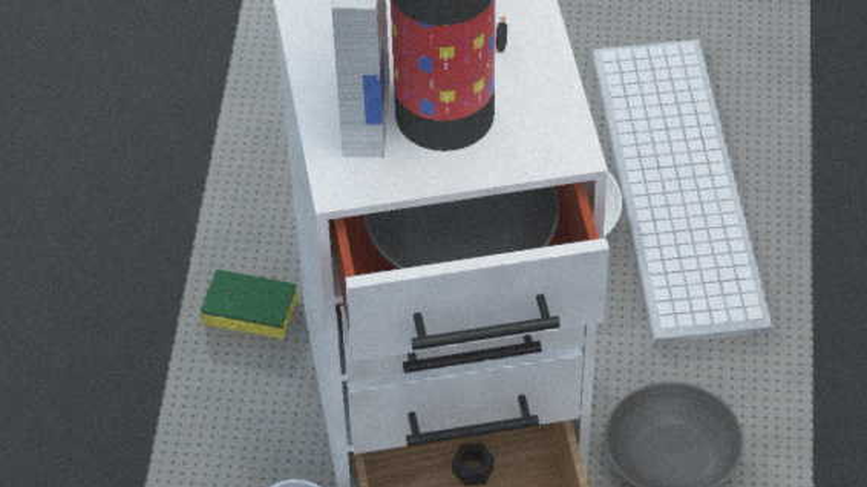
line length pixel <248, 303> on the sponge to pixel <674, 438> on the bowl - 49 centimeters
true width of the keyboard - 13 centimeters
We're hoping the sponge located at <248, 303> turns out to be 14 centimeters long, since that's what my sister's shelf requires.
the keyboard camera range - 257 centimeters
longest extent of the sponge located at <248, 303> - 10 centimeters
